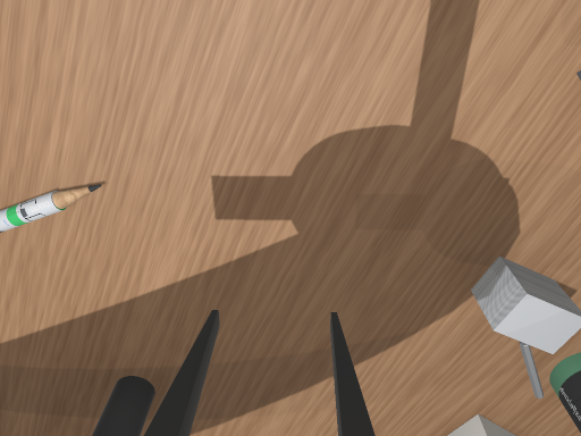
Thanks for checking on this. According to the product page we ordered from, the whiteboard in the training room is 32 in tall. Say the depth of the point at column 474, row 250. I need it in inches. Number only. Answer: 11.9
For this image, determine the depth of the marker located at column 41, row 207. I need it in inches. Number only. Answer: 10.9
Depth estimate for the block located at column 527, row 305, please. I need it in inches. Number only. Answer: 10.7
